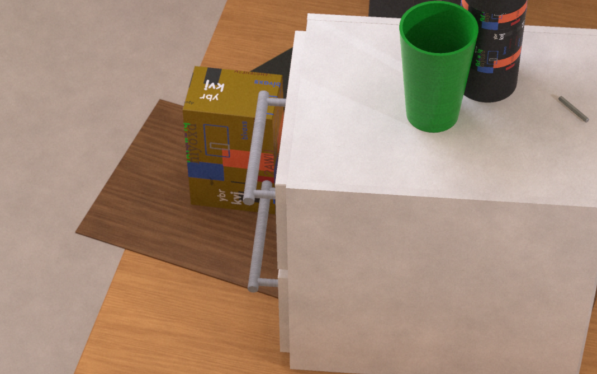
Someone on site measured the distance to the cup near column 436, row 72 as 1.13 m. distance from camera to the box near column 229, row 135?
~1.35 m
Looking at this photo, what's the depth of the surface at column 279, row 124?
~1.37 m
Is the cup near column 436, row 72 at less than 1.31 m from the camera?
yes
